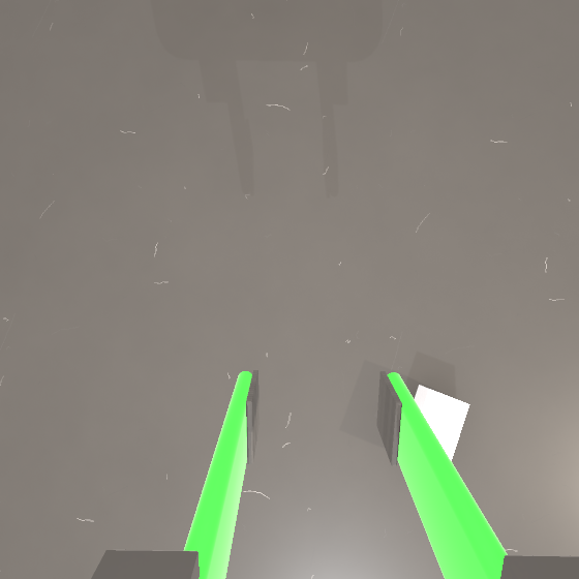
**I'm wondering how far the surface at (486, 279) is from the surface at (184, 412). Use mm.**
Looks like 226 mm.

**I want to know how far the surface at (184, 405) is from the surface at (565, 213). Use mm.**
The distance is about 296 mm.

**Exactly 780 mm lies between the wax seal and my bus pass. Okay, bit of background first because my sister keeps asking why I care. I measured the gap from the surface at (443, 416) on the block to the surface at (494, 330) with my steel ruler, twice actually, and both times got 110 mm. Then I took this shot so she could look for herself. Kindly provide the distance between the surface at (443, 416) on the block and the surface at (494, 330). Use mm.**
It comes to 110 mm.

